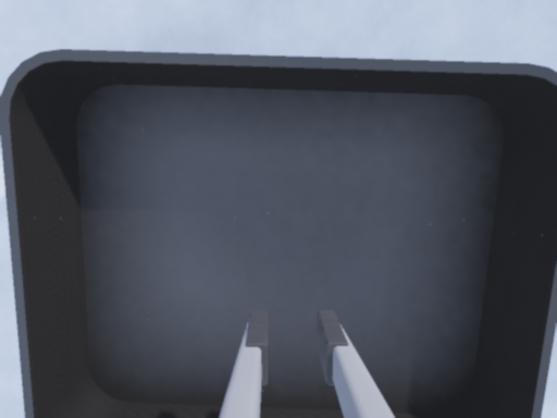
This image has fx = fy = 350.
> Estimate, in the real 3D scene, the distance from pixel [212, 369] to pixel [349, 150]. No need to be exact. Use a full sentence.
Between pixel [212, 369] and pixel [349, 150], the distance is 0.19 meters.
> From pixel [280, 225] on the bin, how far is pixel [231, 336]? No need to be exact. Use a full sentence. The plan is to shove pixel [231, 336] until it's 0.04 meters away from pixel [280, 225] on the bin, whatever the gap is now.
Between pixel [280, 225] on the bin and pixel [231, 336], the distance is 0.09 meters.
